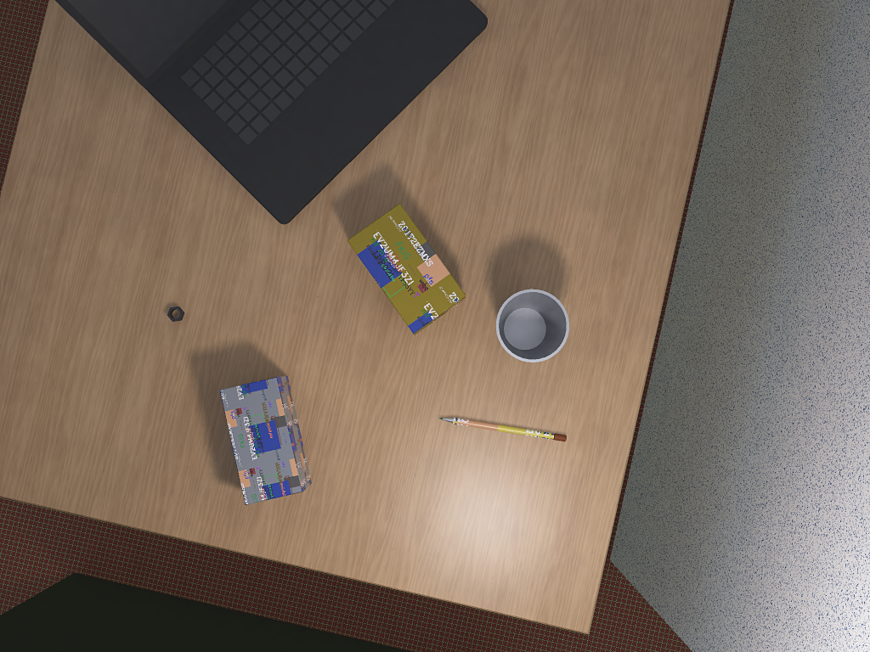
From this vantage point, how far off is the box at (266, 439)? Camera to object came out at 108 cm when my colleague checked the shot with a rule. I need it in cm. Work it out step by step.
Distance ≈ 108.0 cm, as given
There's nothing to calculate: the depth is 108.0 cm.
